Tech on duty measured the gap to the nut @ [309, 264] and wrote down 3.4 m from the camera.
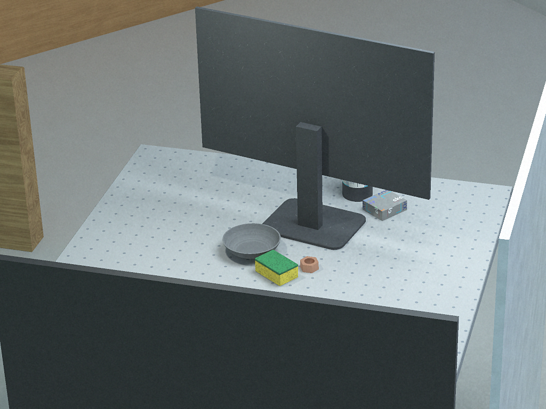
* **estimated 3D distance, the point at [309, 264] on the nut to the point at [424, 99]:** 0.4 m.
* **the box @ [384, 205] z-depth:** 3.6 m.
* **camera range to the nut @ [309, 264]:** 3.4 m.
